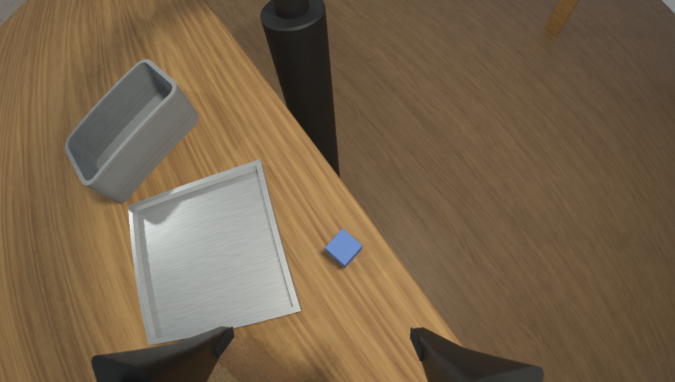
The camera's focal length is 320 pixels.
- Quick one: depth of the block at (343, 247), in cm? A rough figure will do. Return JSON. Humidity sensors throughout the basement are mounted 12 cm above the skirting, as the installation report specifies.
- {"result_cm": 27}
